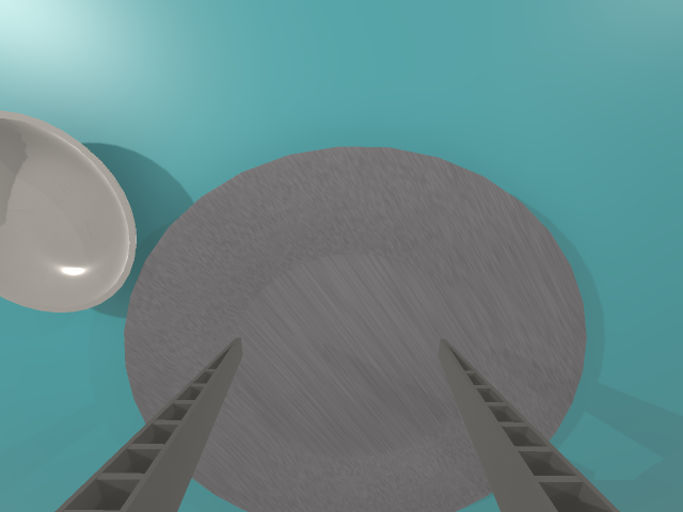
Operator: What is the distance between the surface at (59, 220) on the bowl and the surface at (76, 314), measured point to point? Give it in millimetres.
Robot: 59
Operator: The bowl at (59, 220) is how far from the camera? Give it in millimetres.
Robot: 160
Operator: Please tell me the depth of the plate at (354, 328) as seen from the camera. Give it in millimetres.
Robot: 182
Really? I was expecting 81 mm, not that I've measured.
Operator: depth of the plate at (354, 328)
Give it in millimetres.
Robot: 182
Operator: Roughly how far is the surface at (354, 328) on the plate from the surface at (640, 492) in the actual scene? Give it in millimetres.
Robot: 267
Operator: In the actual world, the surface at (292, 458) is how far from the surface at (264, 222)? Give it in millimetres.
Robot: 169
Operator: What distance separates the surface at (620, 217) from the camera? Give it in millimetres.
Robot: 165
